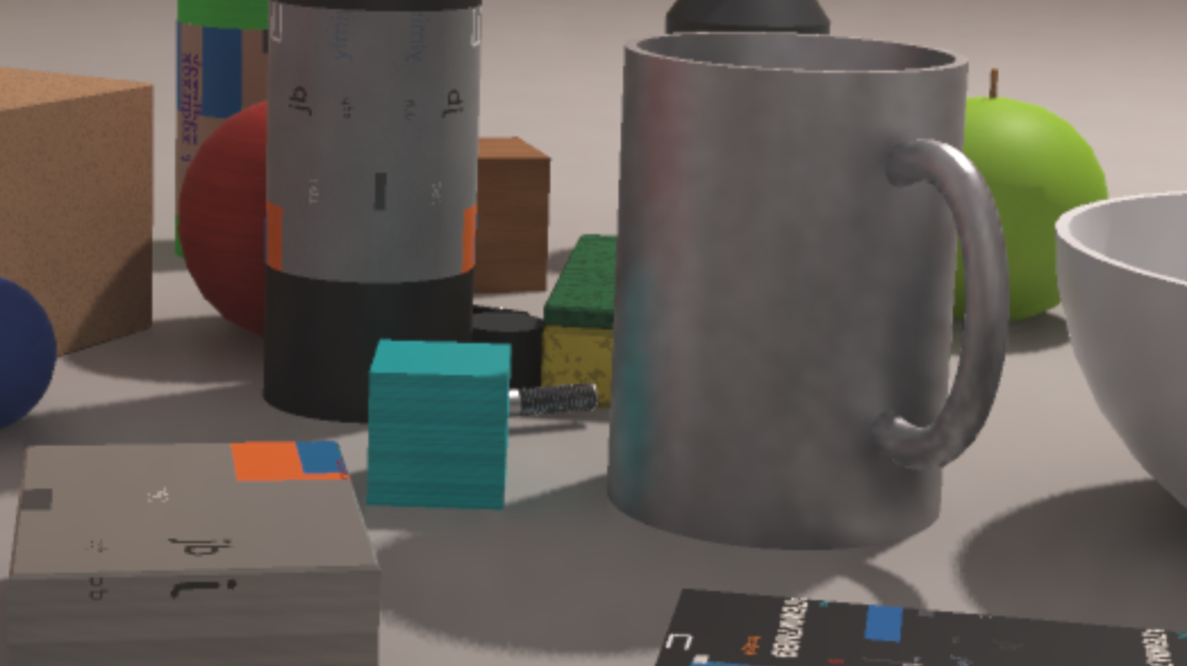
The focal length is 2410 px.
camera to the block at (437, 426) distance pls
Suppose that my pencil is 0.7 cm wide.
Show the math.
Actual size ~ 3.4 cm
Endpoints: (370, 422), (508, 427)
Size in the image = sqrt((508 - 370)**2 + (427 - 422)**2) = 138 px
Distance from the camera = focal length * actual size / size in the image = 2410 * 3.4 / 138 = 59.4 cm
